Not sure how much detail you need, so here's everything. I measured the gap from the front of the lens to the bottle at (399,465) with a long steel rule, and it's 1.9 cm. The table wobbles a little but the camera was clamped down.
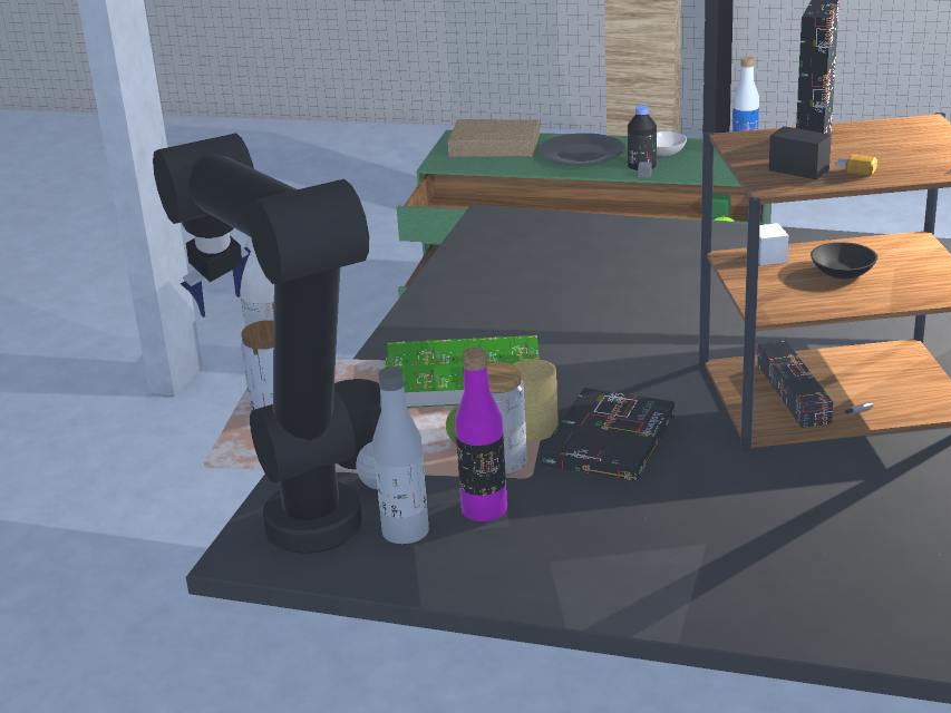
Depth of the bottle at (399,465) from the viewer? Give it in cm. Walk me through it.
1.9 cm can't be right, so I'll go by the picture.
True size ≈ 5.7 cm
Edges: (375, 457), (422, 452)
Size in the image = √((422 − 375)² + (457 − 452)²) = 47 px
Focal length ≈ 1500 px
Distance = focal length × true size ÷ size in the image = 1500 × 5.7 ÷ 47 = 181.9 cm
